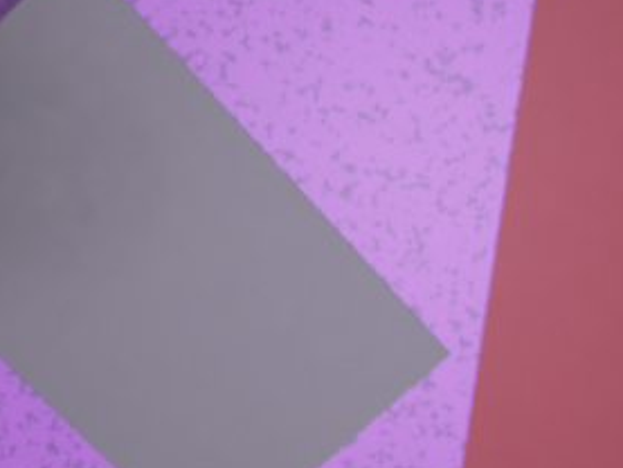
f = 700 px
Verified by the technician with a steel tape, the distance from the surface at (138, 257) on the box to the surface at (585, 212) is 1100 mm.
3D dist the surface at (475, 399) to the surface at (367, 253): 966 mm
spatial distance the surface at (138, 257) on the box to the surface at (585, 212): 1100 mm
